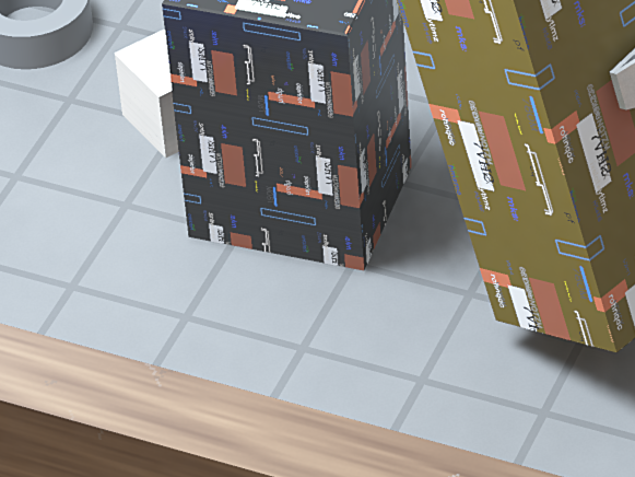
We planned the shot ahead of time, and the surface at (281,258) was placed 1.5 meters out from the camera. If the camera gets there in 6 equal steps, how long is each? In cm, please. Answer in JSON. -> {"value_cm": 25}
